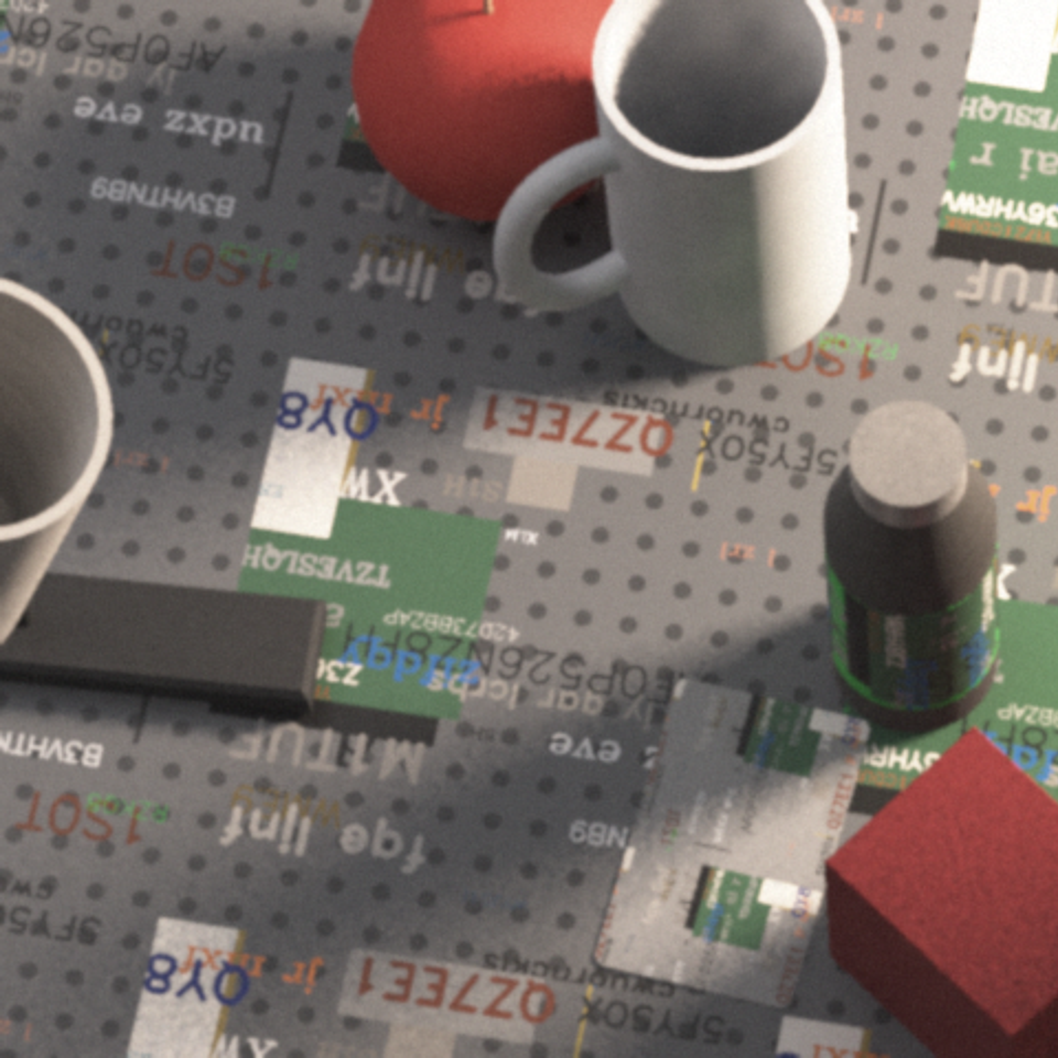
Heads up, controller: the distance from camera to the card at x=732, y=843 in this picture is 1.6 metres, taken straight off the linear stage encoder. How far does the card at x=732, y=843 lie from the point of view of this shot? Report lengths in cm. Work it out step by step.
Distance from the camera ≈ 160.0 cm (from the question)
Answer: 160.0 cm
